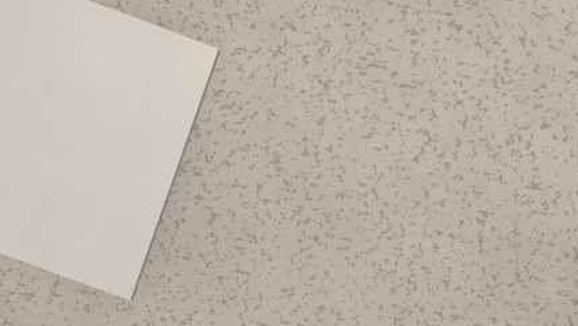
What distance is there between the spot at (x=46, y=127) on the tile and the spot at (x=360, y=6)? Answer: 4.9 inches
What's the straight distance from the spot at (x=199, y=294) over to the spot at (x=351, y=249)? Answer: 2.4 inches
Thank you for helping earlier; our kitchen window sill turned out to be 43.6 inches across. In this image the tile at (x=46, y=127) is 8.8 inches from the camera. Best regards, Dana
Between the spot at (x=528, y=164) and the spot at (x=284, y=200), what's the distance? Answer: 3.6 inches
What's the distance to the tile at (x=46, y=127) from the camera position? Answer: 8.8 inches
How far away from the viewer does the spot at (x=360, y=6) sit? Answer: 8.4 inches
